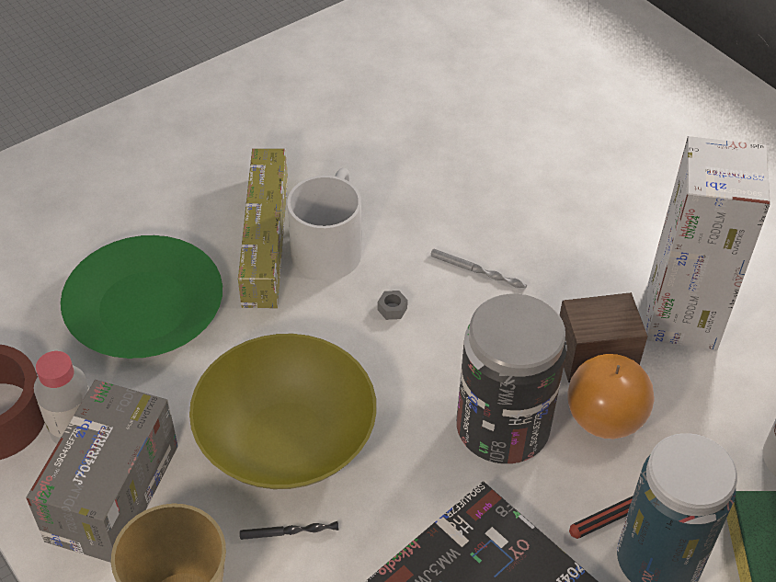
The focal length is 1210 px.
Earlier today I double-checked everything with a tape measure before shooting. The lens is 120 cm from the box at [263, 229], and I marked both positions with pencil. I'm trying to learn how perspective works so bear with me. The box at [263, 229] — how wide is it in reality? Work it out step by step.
Depth = 120.0 cm (given)
Endpoints: (244, 226), (283, 230)
Size in pixels = √((283 − 244)² + (230 − 226)²) = 39 px
Actual size = depth × size in pixels ÷ focal length = 120.0 × 39 ÷ 1210 = 3.9 cm
